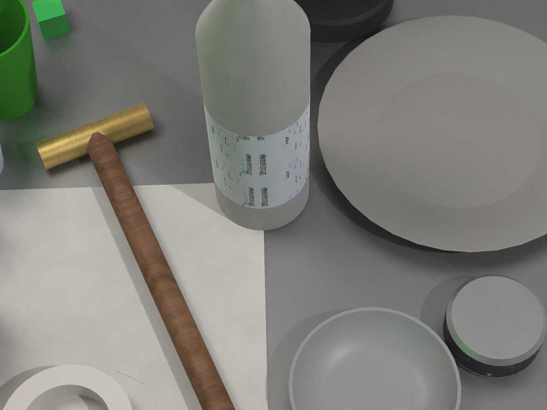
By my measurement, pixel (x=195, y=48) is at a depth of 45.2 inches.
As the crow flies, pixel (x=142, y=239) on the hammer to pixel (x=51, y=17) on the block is 10.9 inches.
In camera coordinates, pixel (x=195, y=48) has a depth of 45.2 inches.
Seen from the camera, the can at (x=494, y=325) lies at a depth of 37.3 inches.
